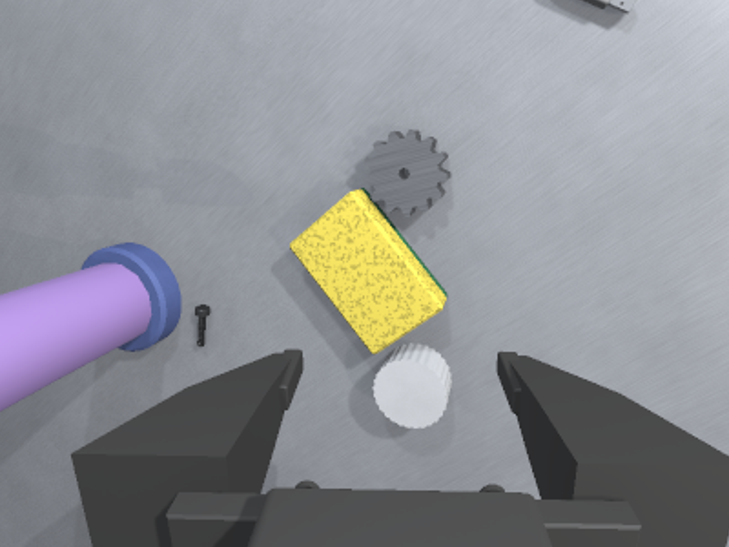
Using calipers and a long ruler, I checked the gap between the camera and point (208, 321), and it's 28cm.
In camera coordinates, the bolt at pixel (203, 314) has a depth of 27cm.
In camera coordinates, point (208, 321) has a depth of 28cm.
